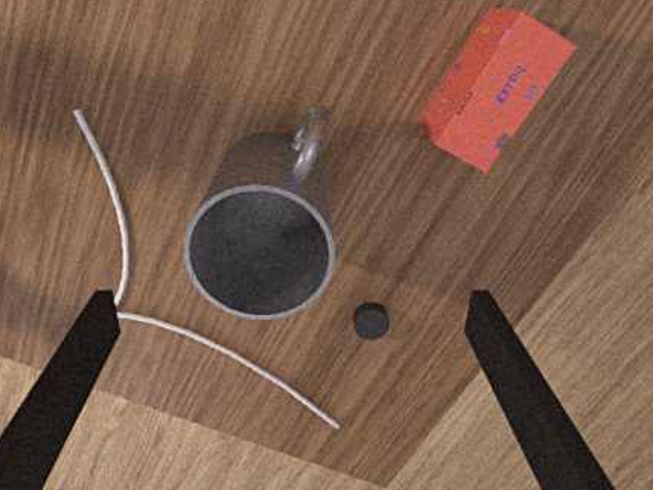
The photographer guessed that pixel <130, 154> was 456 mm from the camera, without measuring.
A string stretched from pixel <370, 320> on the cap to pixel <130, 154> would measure 222 mm.
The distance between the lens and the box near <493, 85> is 290 mm.
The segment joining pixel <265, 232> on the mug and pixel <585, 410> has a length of 1696 mm.
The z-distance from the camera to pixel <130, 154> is 357 mm.
